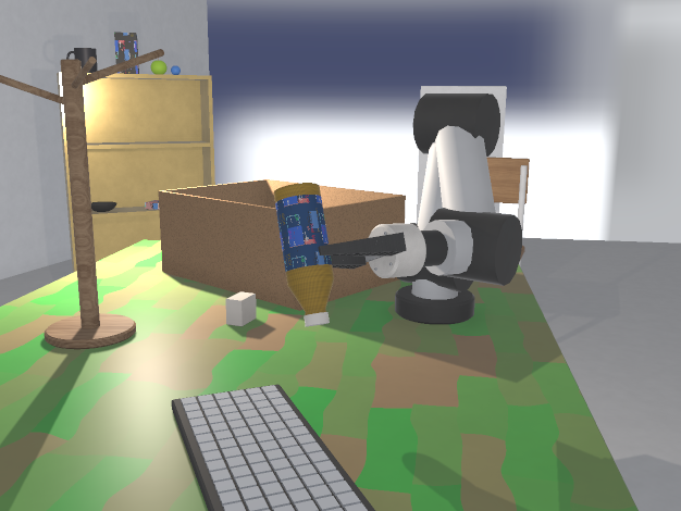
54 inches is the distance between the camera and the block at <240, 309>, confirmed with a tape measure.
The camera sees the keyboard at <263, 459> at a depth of 33 inches.
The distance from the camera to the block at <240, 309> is 54 inches.
